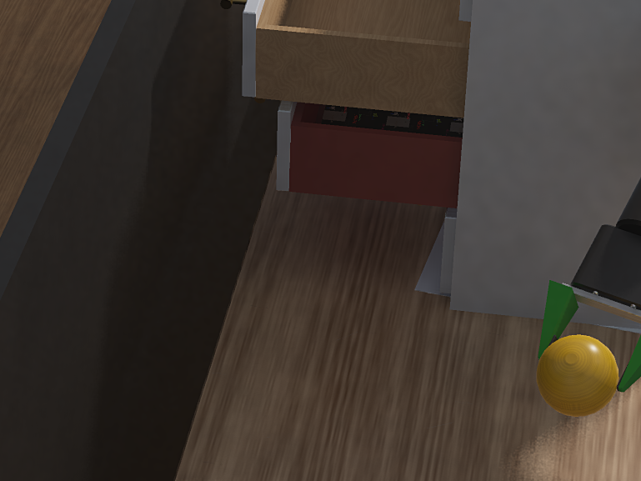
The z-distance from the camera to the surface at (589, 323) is 216 centimetres.
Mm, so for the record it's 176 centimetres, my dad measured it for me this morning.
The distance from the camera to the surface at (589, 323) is 176 centimetres.
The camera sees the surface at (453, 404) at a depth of 168 centimetres.
